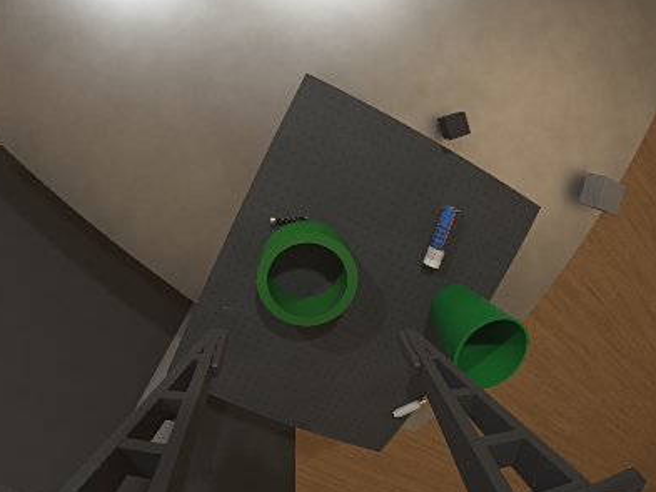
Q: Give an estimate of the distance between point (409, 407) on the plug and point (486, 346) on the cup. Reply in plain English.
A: I'd say 13.9 cm.
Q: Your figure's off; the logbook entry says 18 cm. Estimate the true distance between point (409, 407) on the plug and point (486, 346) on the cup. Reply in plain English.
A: It comes to 18 cm.
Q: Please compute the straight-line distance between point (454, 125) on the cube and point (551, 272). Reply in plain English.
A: It comes to 30.6 cm.
